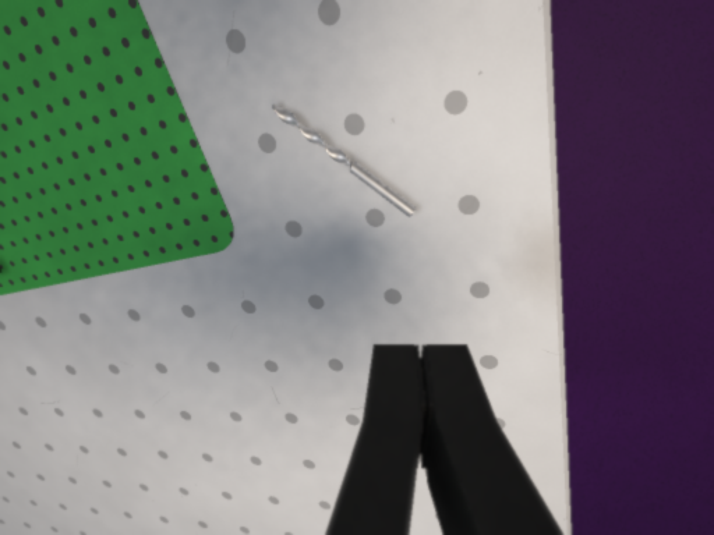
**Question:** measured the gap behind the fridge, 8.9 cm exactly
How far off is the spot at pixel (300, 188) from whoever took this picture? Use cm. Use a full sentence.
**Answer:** The distance between the lens and the spot at pixel (300, 188) is 15.8 cm.

